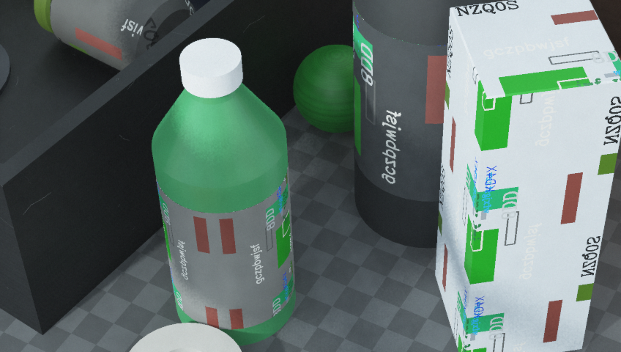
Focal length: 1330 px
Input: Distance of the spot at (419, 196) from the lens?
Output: 76.4 cm.
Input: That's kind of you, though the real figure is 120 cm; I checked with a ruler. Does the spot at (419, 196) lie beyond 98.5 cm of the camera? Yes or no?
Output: Yes.
